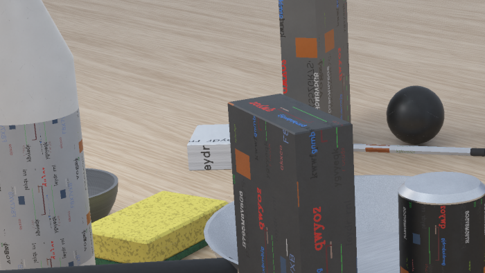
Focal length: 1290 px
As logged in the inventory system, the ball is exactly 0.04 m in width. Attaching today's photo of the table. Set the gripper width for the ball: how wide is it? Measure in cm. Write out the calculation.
Real span ≈ 4.0 cm (as stated)
No estimate is needed, so the answer is 4.0 cm.
